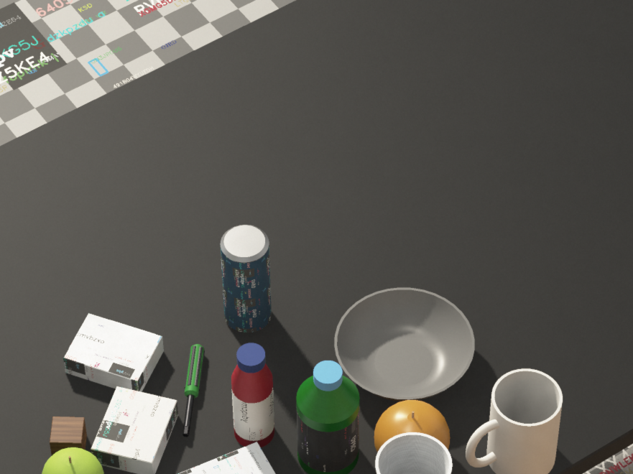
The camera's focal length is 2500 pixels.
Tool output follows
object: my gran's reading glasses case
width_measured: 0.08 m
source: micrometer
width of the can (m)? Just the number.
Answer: 0.05
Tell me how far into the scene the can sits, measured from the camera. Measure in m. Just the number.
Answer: 2.72
